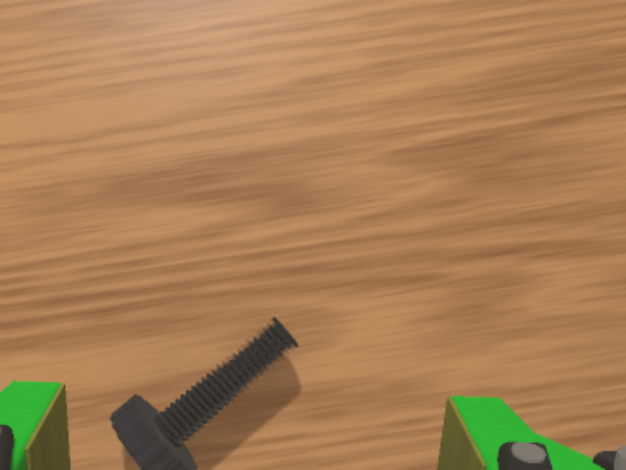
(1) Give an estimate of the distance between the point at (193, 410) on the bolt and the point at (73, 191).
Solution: Approximately 80 mm
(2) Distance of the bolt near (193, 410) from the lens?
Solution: Approximately 192 mm
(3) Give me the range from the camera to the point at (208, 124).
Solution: Approximately 224 mm
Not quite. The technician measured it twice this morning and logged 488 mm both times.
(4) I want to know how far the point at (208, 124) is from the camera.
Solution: 488 mm
